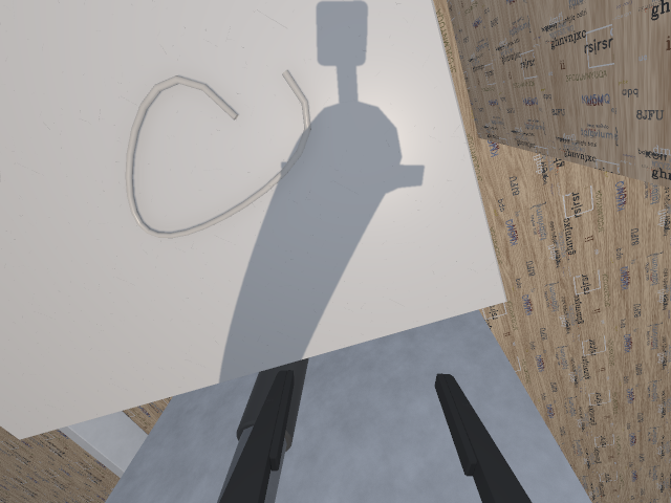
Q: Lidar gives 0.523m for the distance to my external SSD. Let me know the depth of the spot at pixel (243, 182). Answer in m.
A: About 0.303m
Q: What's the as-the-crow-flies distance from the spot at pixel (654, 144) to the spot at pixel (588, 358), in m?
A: About 1.52m
